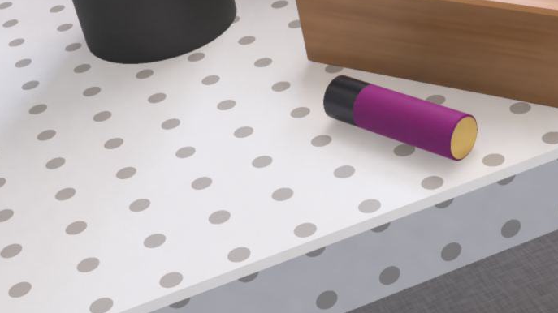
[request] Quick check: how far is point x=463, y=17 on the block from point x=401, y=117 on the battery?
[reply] About 38 mm apart.
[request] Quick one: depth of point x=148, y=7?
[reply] 401 mm or so.
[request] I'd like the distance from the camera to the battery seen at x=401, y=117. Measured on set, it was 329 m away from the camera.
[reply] Roughly 329 mm. The 329 m figure must have the wrong number or unit.
